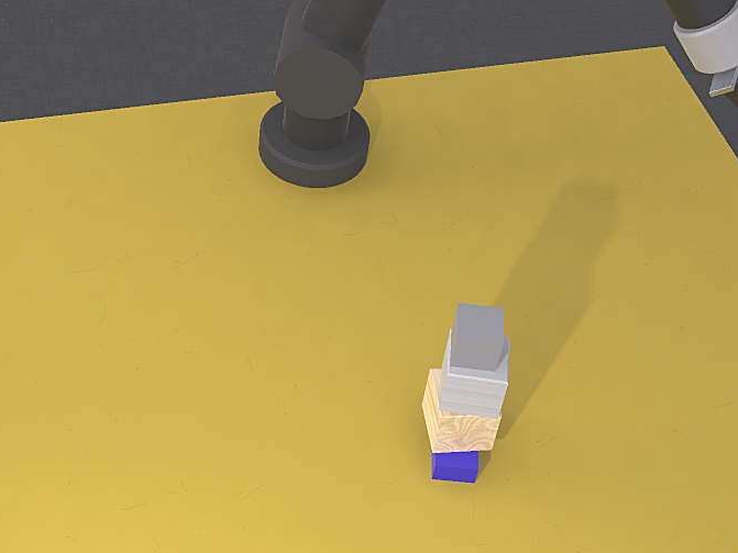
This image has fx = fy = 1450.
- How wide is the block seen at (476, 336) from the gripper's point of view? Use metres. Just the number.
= 0.04
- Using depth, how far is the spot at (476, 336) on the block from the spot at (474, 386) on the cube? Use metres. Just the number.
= 0.05
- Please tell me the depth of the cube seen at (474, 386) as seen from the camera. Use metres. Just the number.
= 1.25
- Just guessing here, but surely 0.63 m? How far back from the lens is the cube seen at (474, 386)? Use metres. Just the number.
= 1.25
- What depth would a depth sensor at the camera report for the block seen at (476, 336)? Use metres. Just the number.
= 1.22
